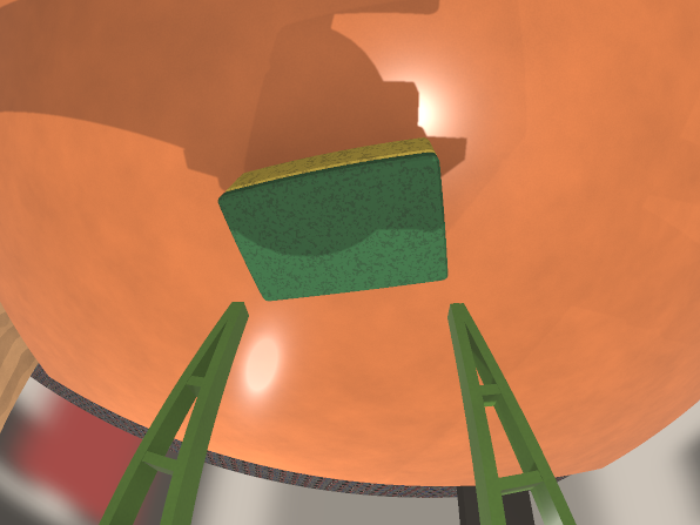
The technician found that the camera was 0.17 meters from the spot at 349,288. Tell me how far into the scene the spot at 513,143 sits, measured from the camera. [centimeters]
About 14.6 centimeters.
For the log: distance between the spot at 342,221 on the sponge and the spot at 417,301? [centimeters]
About 9.9 centimeters.
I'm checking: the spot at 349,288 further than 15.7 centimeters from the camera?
Yes.
